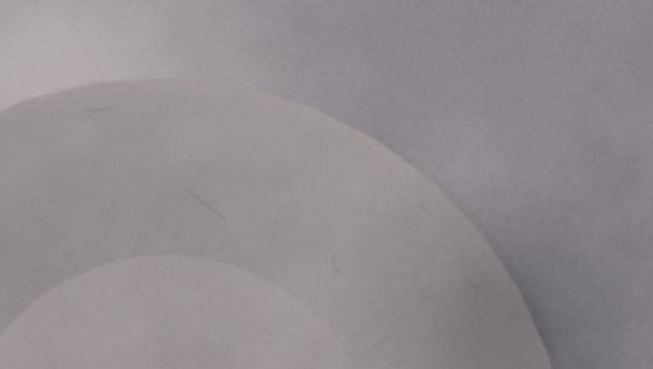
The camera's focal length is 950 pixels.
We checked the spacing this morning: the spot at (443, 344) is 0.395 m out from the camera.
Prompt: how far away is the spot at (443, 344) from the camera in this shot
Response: 0.395 m

